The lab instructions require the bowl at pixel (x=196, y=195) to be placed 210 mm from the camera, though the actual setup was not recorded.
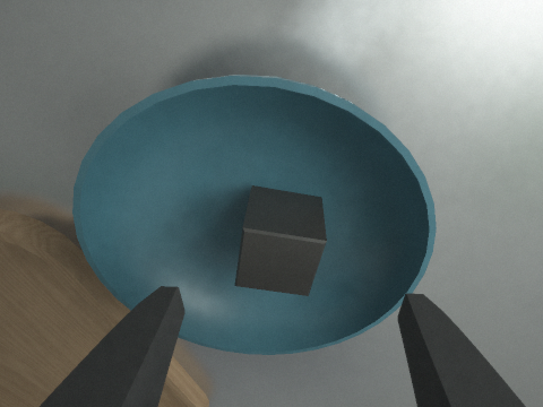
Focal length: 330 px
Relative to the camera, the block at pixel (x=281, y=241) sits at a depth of 152 mm.
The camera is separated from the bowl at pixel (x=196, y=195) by 188 mm.
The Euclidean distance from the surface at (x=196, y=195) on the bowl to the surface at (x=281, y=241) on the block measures 63 mm.
